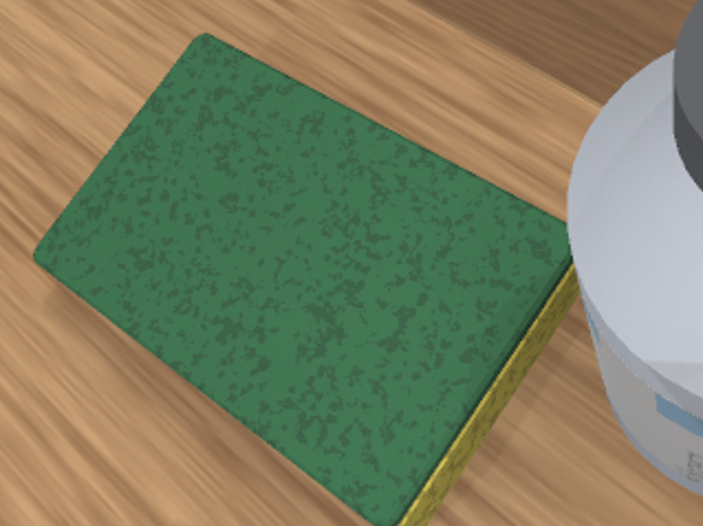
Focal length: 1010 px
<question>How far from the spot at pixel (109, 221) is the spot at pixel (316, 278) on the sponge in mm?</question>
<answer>58mm</answer>
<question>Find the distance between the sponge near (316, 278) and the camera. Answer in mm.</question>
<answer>228mm</answer>
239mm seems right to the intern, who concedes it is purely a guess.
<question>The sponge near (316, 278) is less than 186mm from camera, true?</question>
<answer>no</answer>
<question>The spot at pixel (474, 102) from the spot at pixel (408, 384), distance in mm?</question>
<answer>85mm</answer>
